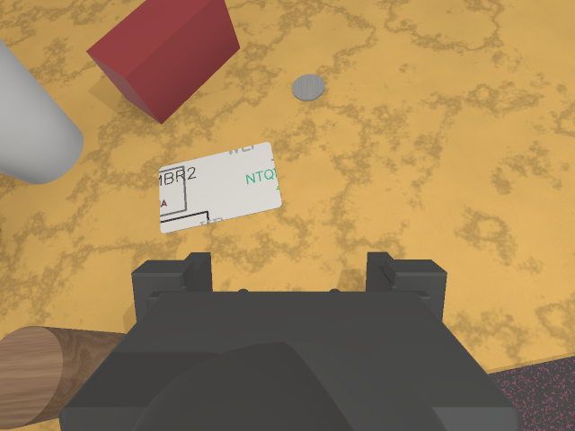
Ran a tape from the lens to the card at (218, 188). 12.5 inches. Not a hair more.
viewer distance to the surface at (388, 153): 12.1 inches.
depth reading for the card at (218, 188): 12.5 inches.
